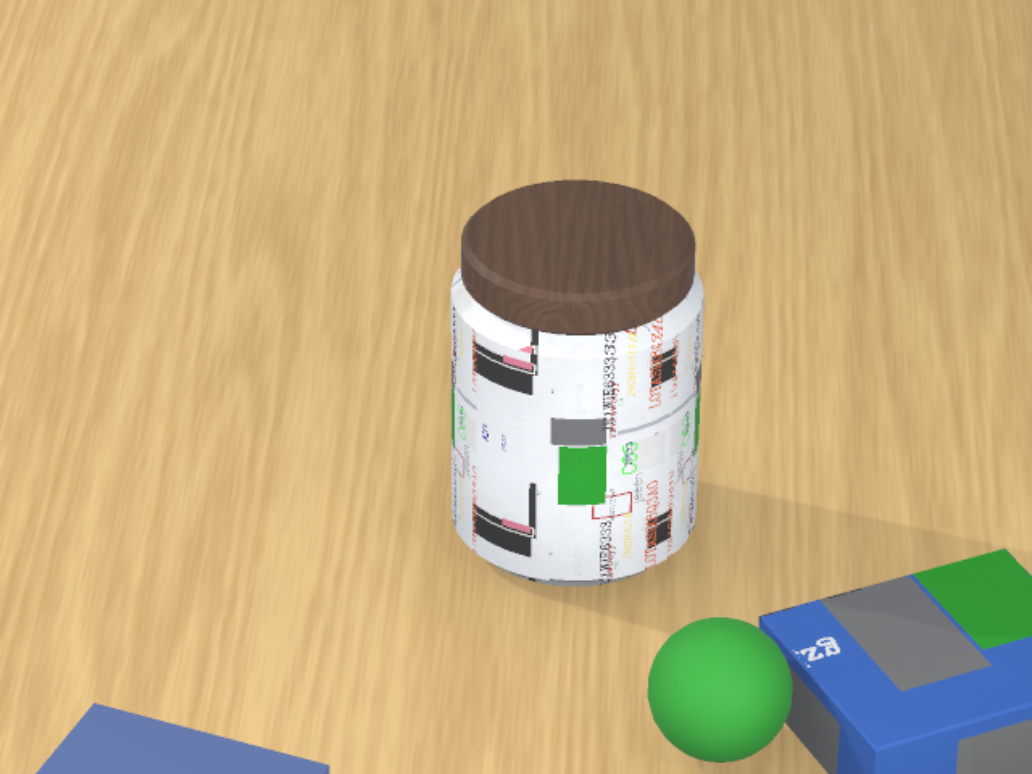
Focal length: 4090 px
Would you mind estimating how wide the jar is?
0.077 metres
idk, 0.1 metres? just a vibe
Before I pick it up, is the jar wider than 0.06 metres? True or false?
true
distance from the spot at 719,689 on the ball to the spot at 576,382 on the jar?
0.111 metres
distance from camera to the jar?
1.239 metres
